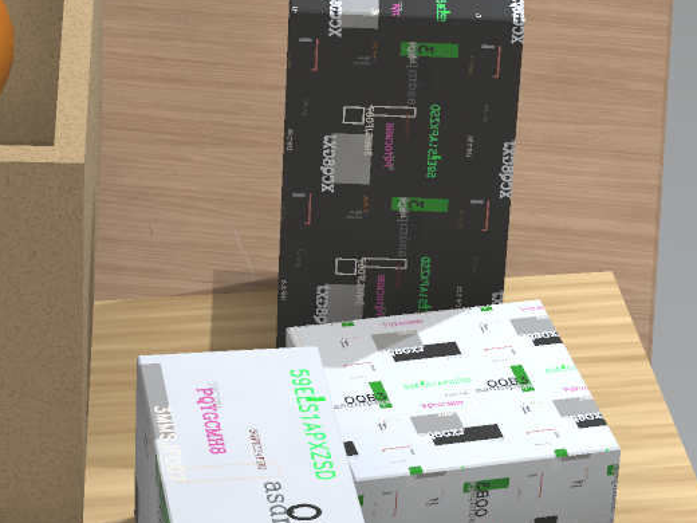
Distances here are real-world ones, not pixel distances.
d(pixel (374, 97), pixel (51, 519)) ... 0.21 m
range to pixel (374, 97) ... 1.52 m
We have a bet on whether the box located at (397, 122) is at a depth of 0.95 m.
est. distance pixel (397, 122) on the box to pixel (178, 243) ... 0.17 m
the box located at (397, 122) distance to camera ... 1.53 m
